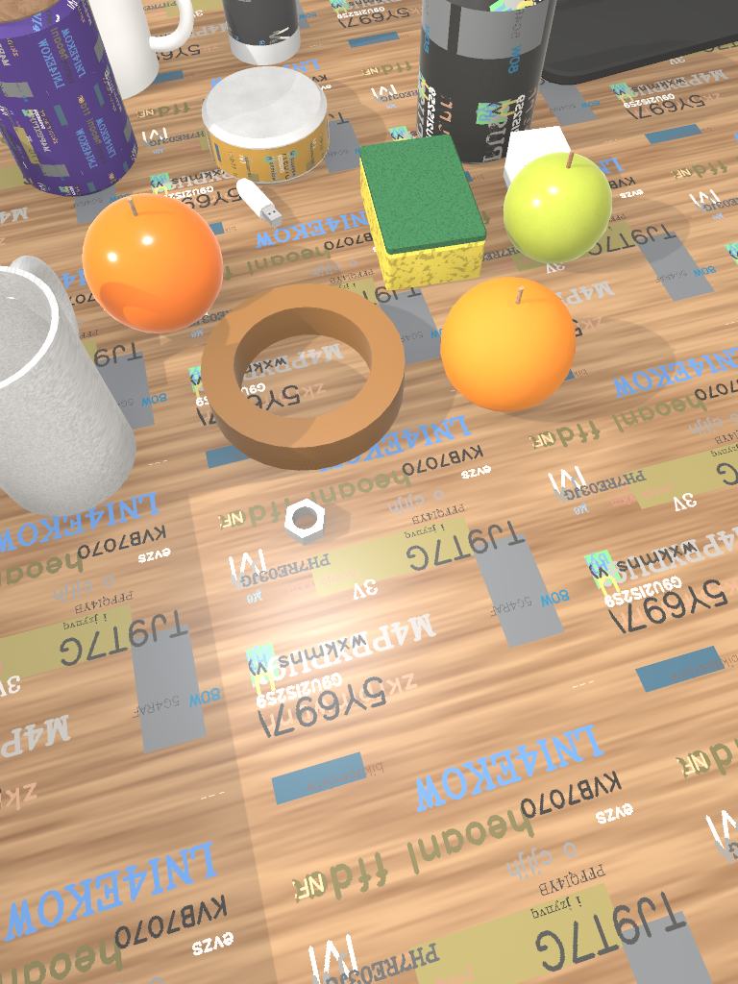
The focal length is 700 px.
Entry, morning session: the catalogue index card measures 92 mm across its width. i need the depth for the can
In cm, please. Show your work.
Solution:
Physical size ≈ 8.1 cm
Opposite edges: (205, 130), (327, 120)
Size in the image = sqrt((327 - 205)^2 + (130 - 120)^2) = 122 px
Depth = focal length * physical size / size in the image = 700 * 8.1 / 122 = 46.5 cm
